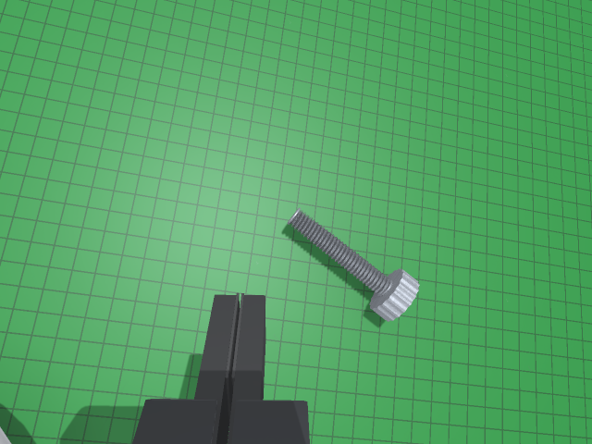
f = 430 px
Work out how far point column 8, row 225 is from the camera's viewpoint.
22.1 cm

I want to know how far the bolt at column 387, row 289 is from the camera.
24.1 cm

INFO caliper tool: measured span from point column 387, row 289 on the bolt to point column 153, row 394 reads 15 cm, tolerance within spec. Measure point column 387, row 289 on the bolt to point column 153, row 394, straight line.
15 cm

